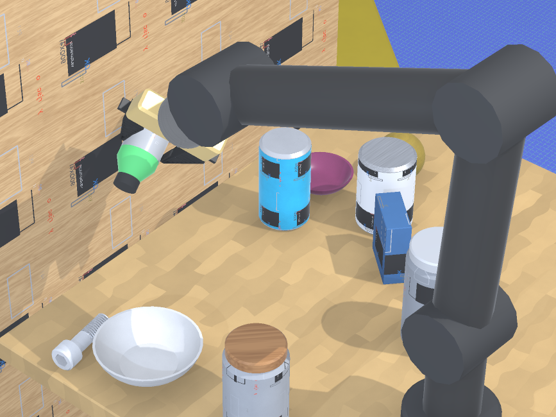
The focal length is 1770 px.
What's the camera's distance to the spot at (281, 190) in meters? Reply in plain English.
Roughly 2.23 metres.
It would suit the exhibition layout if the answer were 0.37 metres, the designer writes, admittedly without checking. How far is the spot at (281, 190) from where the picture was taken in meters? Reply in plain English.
Looks like 2.23 metres.
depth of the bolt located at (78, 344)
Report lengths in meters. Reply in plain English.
Depth: 2.06 metres.
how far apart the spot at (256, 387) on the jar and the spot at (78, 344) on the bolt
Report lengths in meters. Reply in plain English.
I'd say 0.27 metres.
